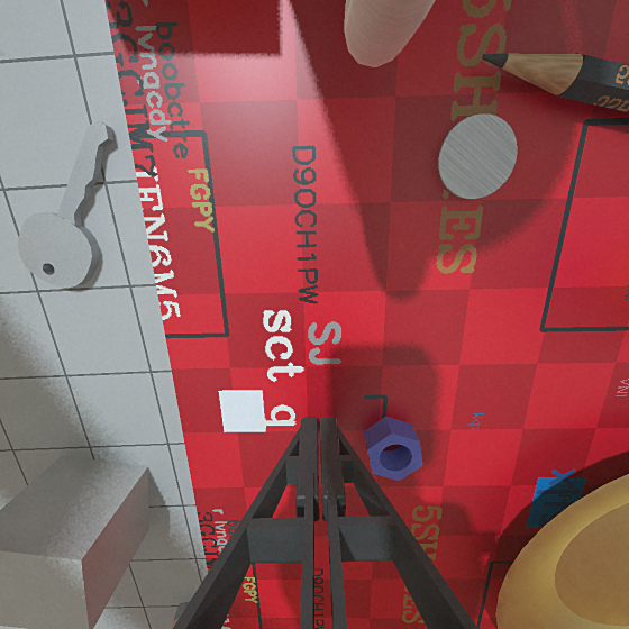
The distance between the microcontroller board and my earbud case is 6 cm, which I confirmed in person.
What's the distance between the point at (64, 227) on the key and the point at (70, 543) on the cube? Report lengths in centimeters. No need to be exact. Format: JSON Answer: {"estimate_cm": 10}
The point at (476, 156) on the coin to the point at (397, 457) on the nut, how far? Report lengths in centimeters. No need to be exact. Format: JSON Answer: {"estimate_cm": 11}
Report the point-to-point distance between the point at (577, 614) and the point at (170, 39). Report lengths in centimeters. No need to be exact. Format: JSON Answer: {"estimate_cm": 29}
